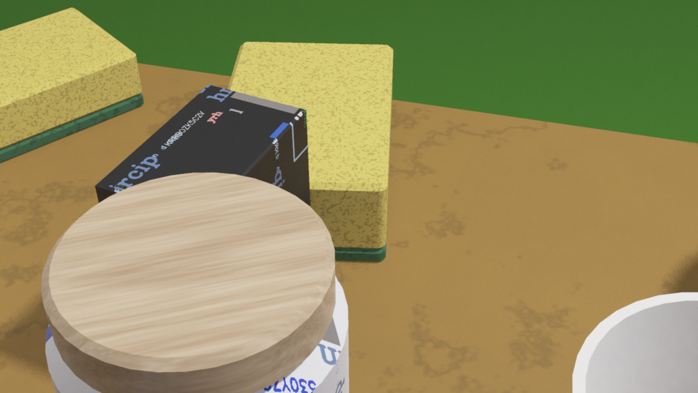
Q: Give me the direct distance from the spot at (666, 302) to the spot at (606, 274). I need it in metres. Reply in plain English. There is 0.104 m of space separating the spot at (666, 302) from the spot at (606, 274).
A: The stated value is 0.104 m.
